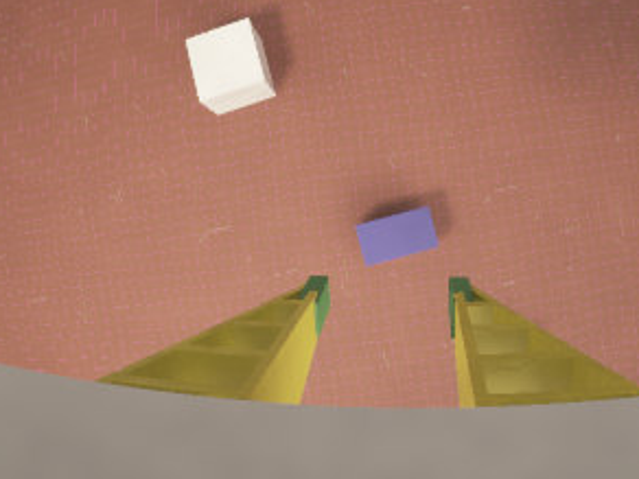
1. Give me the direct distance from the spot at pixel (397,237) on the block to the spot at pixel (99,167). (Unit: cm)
25.7
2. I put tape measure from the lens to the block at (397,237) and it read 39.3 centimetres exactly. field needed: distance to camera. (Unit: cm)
39.3
